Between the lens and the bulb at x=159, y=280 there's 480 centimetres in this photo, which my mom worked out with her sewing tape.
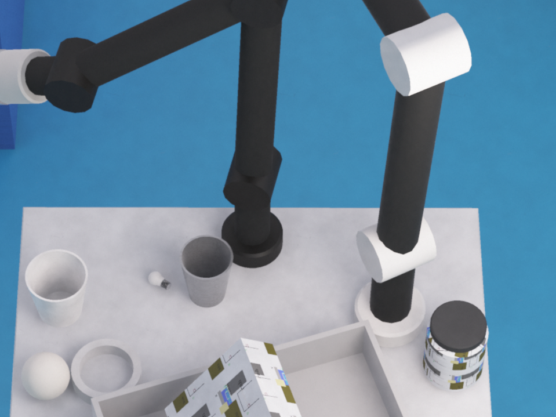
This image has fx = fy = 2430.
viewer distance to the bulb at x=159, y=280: 480 centimetres
